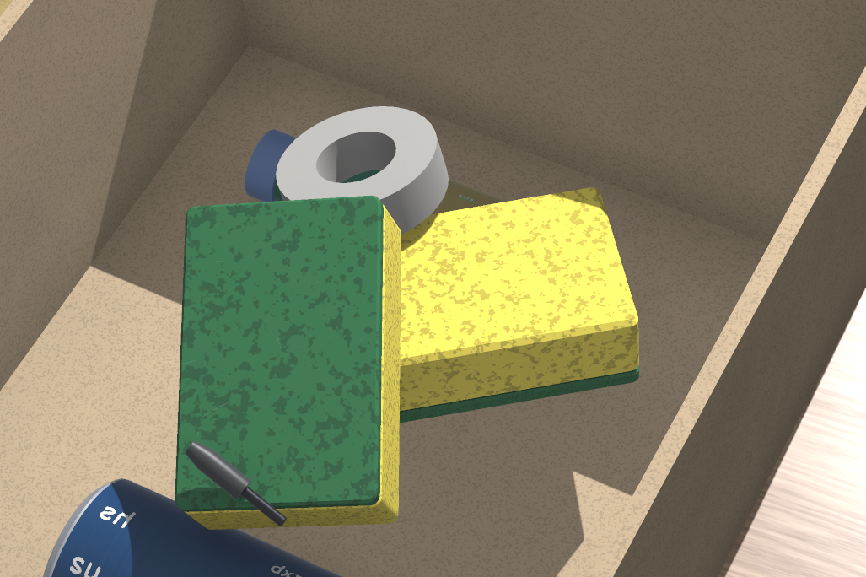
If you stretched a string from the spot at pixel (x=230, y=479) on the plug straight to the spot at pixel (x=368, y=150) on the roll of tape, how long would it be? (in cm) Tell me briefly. 17.4 cm or so.
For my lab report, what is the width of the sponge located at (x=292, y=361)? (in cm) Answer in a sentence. I'd put it at 7.8 cm.
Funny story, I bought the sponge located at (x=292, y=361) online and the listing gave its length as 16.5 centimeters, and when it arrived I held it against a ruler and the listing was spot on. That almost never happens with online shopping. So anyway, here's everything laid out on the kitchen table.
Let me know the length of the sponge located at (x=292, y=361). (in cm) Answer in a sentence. It's 16.5 cm long.
